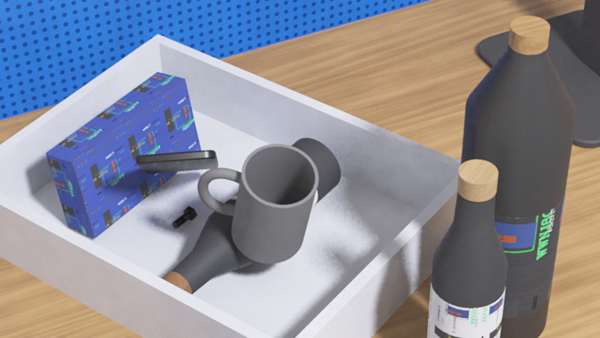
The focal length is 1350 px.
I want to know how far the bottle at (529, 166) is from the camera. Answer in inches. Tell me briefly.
Estimated at 42.2 in.
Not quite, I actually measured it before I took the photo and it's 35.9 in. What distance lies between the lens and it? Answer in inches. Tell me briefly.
You said it's 35.9 in.
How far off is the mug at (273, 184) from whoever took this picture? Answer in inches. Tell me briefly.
That's 41.4 in.
